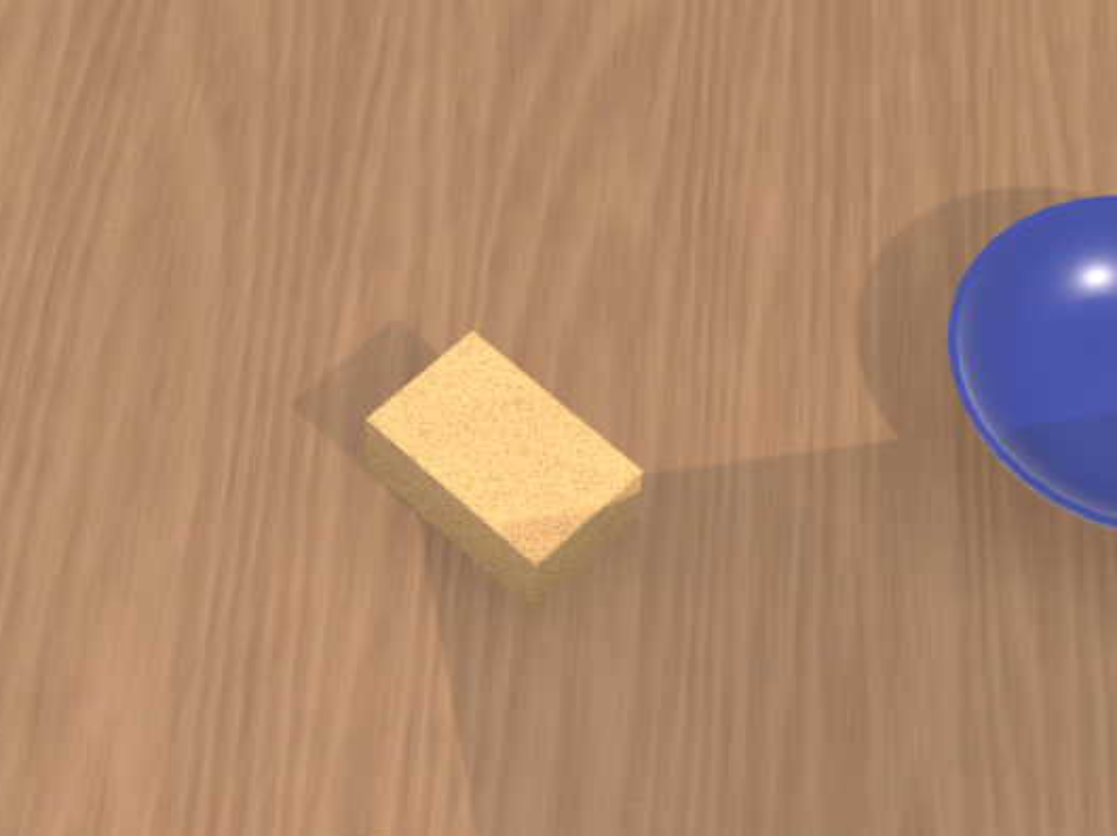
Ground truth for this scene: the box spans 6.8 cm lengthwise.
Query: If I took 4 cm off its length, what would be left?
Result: It works out to 2.8 cm.
